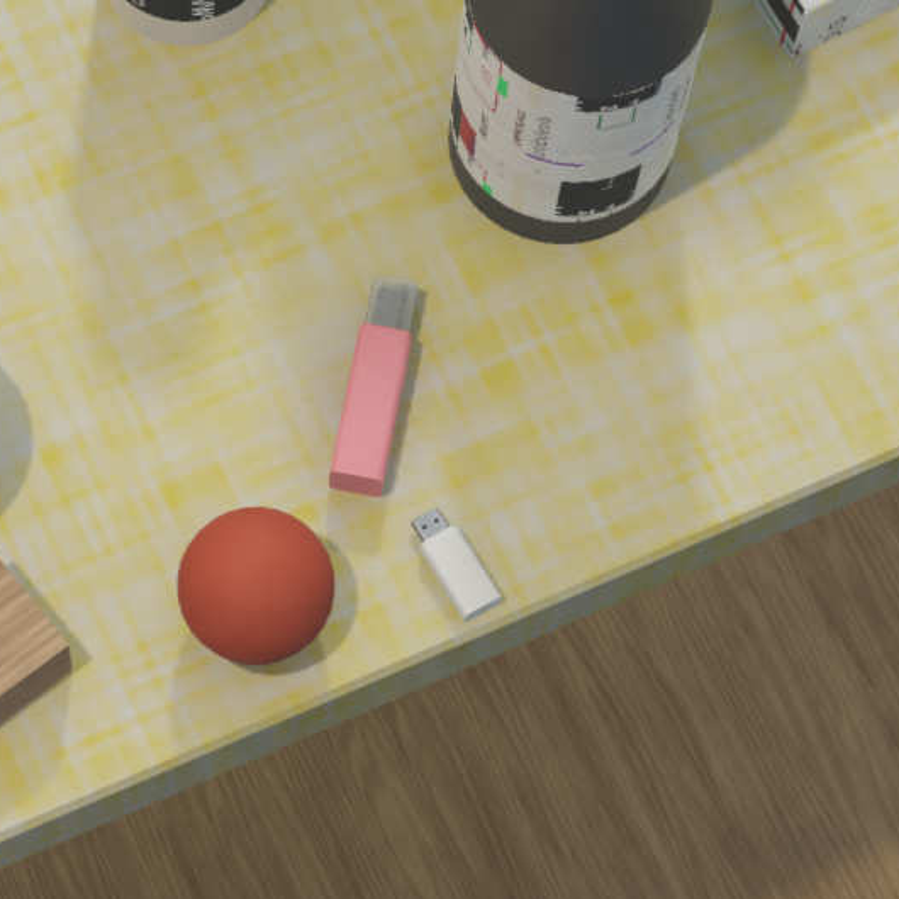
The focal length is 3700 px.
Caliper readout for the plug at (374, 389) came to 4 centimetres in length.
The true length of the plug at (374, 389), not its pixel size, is 4 centimetres.
